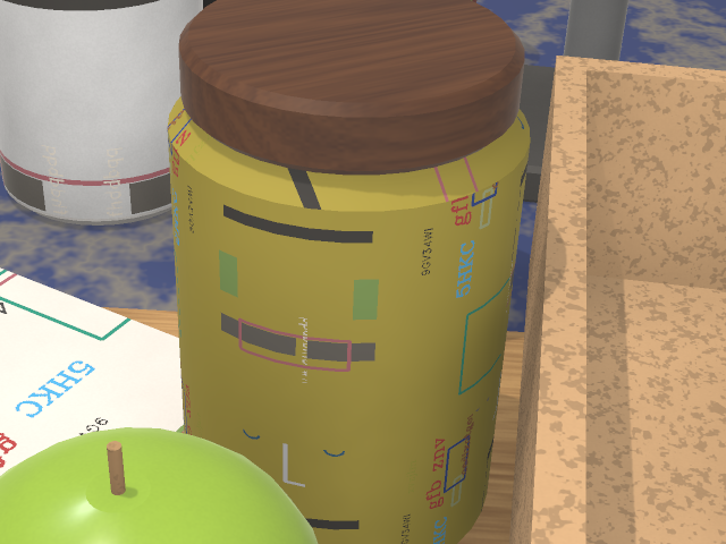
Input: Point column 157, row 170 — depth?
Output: About 42 centimeters
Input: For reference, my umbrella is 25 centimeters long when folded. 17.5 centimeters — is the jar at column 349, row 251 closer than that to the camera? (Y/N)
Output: N
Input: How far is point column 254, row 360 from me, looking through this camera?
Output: About 25.6 centimeters
